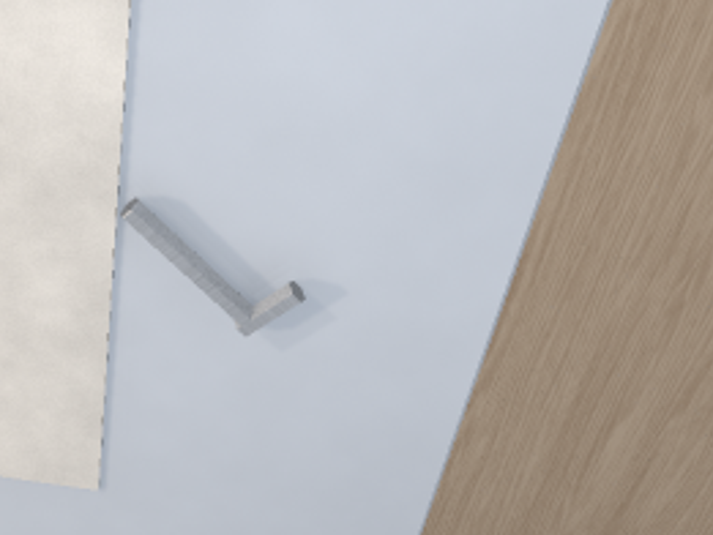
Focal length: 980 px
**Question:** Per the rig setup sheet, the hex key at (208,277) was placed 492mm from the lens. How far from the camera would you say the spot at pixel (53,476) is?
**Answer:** 591mm

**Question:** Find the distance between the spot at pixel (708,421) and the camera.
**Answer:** 1828mm

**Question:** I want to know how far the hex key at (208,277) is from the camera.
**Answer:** 492mm

